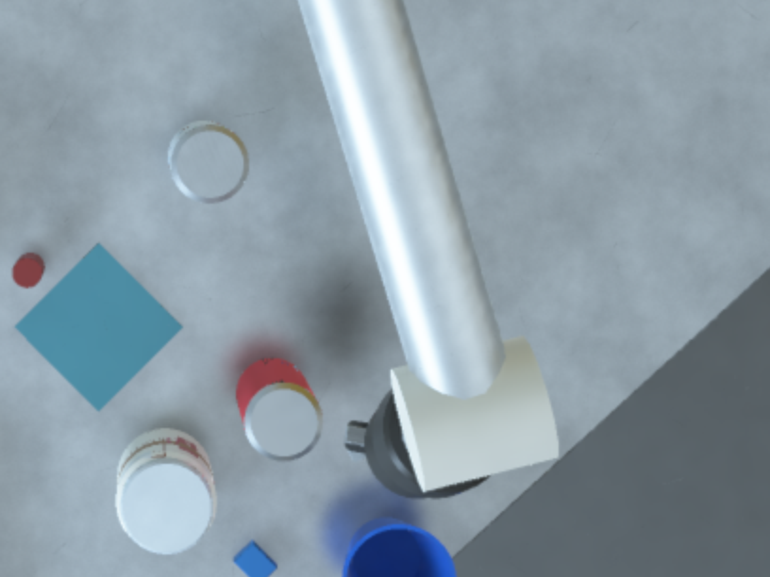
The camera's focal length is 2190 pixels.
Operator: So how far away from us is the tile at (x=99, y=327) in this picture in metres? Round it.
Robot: 1.6
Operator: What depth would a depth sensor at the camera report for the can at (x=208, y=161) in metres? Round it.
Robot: 1.5
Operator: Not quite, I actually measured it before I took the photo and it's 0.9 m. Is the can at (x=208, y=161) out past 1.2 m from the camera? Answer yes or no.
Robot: no
